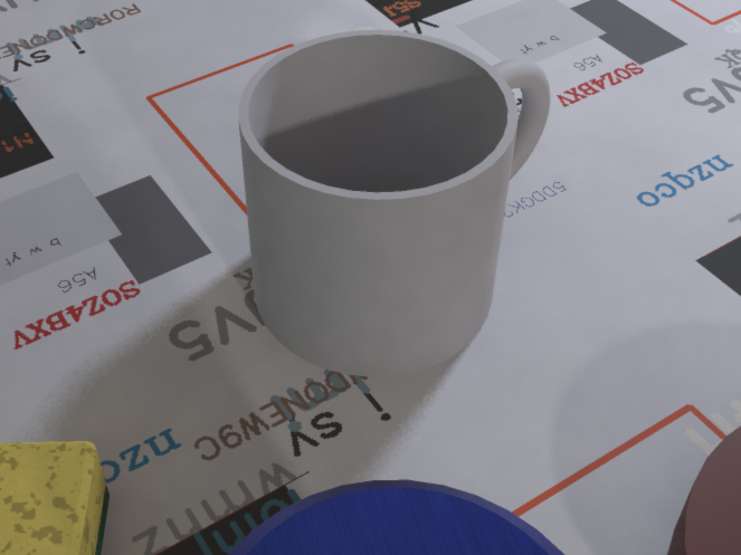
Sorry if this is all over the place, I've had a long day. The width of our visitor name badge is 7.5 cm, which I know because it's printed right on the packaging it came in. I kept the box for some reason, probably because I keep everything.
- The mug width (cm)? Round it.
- Around 8 cm, I'd say.
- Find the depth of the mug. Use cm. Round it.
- Depth: 30 cm.
